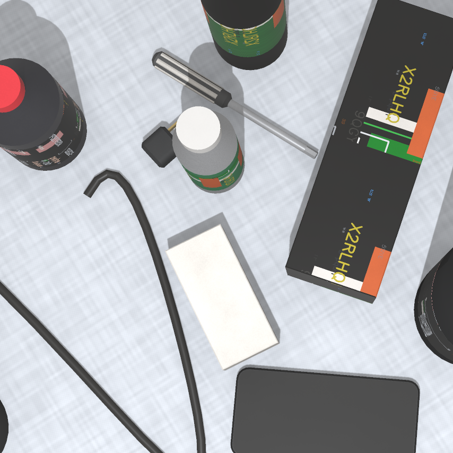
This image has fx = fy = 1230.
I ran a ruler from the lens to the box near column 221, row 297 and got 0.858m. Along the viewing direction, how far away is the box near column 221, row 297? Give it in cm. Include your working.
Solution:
Depth = 85.8 cm, as given
No estimate is needed, so the answer is 85.8 cm.
